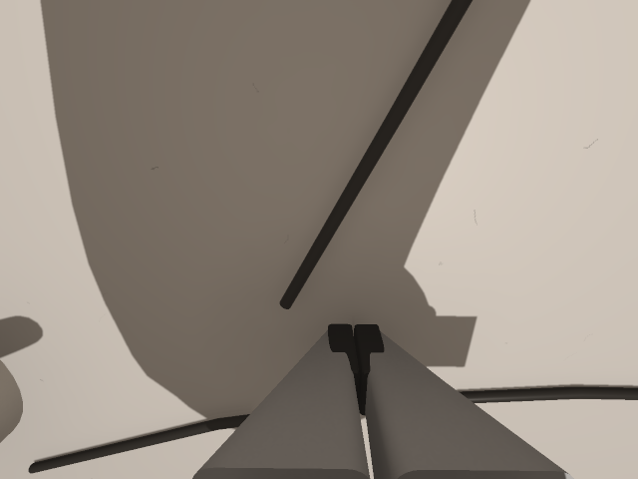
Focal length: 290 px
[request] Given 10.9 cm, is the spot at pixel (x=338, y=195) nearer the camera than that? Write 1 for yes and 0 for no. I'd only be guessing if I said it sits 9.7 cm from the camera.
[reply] 1
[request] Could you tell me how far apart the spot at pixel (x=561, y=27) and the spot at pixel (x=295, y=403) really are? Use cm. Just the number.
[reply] 10
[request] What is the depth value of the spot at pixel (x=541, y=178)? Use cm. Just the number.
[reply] 7.6
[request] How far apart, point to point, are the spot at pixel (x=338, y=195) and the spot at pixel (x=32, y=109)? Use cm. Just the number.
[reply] 8
